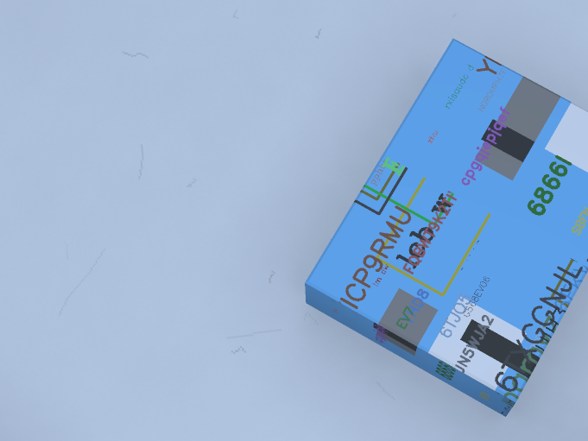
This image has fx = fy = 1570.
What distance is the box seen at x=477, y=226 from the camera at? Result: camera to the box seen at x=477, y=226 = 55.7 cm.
55.7 cm.
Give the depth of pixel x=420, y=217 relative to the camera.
55.8 cm.
